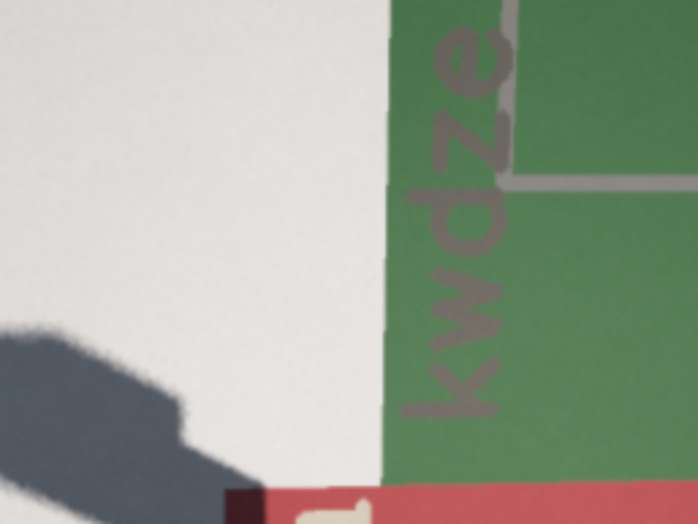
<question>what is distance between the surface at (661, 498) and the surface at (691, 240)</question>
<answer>6 cm</answer>
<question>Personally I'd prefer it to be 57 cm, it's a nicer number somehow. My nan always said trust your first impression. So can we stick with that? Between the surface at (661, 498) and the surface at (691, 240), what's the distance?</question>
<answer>6 cm</answer>
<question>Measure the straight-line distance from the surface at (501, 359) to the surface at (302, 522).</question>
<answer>6 cm</answer>
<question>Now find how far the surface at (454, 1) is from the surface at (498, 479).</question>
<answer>11 cm</answer>
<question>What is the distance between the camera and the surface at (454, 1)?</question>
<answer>17 cm</answer>
